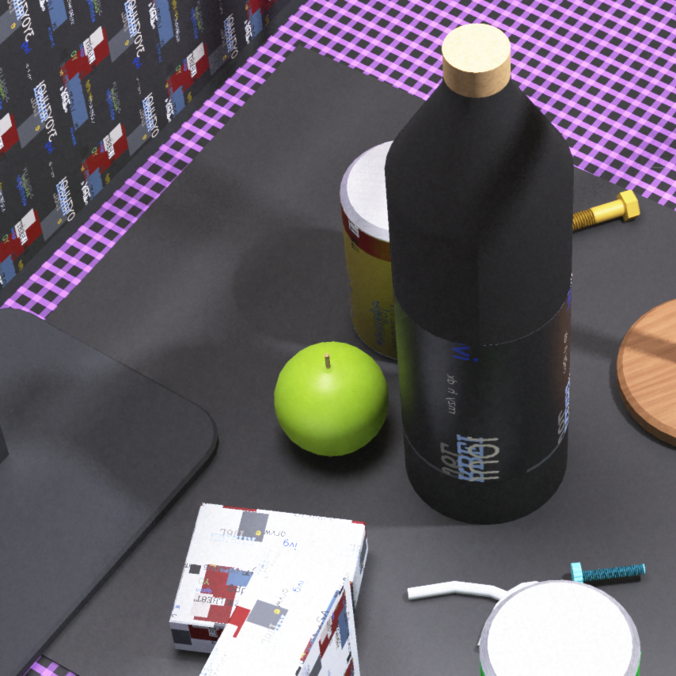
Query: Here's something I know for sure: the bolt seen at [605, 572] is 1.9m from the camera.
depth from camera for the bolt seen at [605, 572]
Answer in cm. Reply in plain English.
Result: In camera coordinates, the bolt seen at [605, 572] has a depth of 190 cm.
